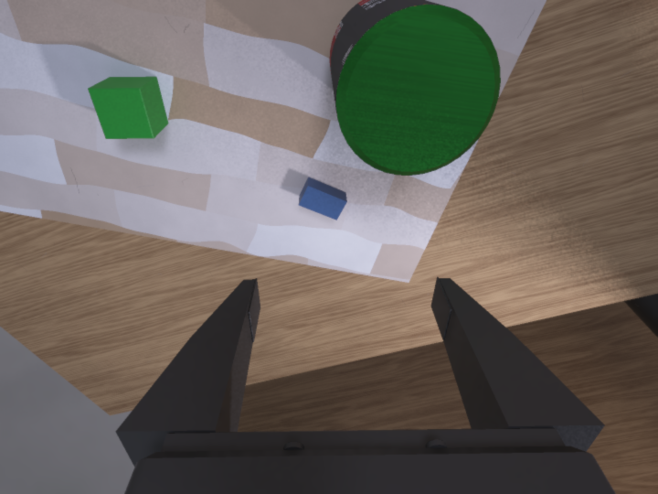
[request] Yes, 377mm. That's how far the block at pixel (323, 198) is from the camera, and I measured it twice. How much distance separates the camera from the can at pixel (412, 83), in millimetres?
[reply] 205
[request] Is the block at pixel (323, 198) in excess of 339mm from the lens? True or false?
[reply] true
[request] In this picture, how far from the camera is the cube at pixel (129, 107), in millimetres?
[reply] 302
